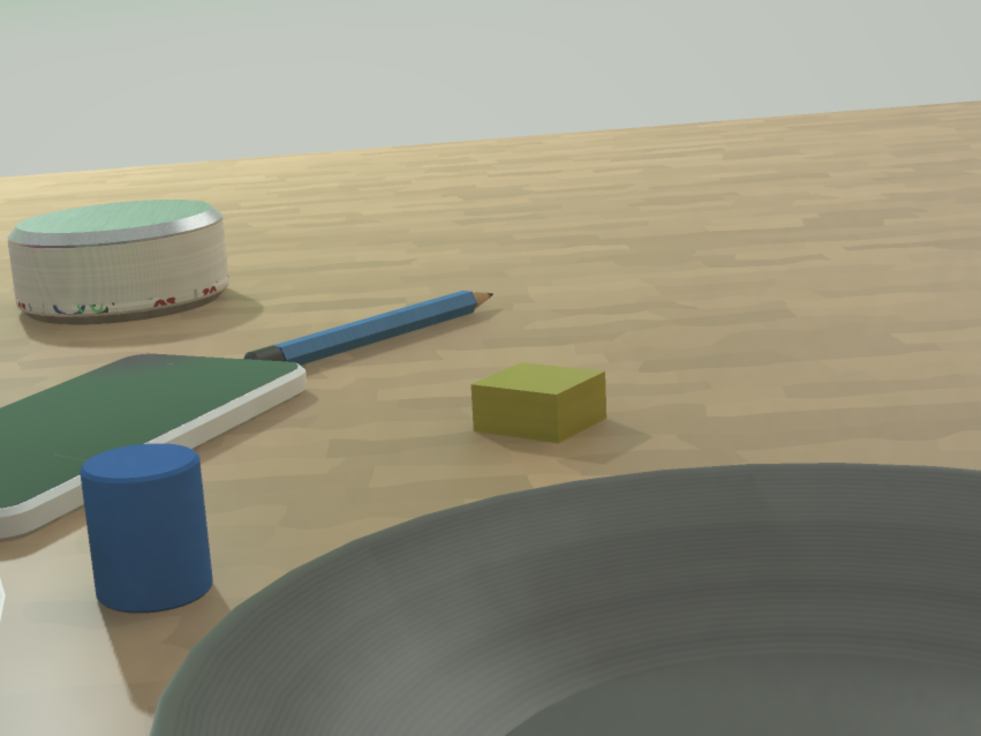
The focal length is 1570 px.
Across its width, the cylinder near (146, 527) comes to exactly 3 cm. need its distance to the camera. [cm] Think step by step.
Actual size ≈ 3.0 cm (given)
Endpoints: (87, 535), (205, 521)
Size in the image = sqrt((205 - 87)^2 + (535 - 521)^2) = 119 px
Distance = focal length * actual size / size in the image = 1570 * 3.0 / 119 = 39.6 cm
